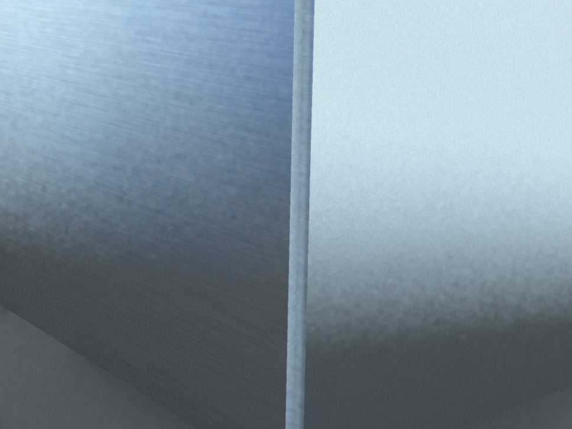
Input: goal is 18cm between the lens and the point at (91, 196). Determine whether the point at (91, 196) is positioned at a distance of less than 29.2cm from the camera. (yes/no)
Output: no
